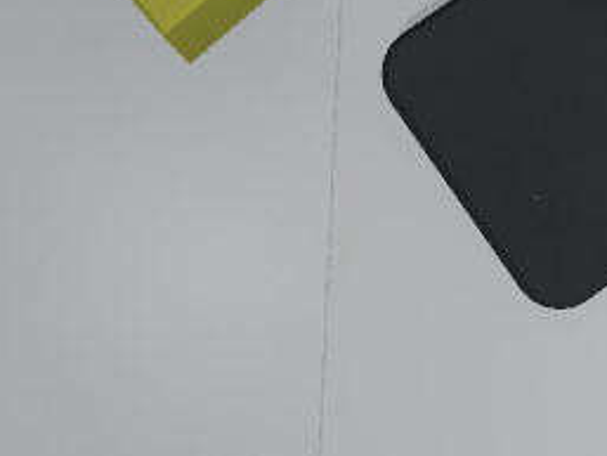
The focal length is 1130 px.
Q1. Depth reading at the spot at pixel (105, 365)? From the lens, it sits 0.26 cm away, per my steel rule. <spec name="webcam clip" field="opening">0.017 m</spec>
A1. It looks closer to 0.263 m, so I'd double-check that 0.26 cm.

